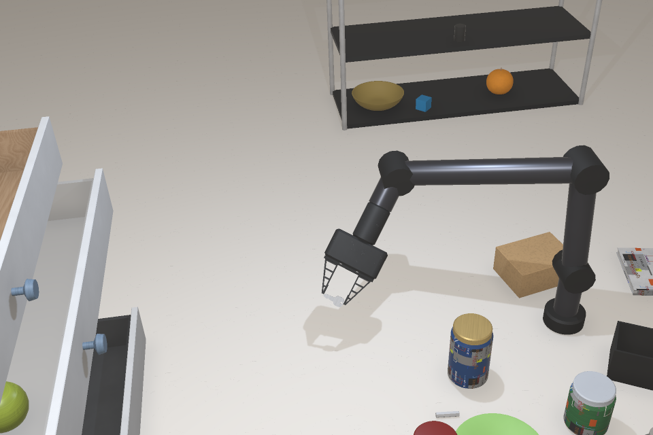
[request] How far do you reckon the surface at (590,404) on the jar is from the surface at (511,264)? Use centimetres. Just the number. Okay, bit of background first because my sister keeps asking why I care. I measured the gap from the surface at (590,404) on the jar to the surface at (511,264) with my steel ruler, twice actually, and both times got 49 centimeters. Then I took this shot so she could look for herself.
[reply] 49
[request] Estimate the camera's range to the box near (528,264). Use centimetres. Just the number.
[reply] 193
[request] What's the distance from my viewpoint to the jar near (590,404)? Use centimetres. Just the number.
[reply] 152
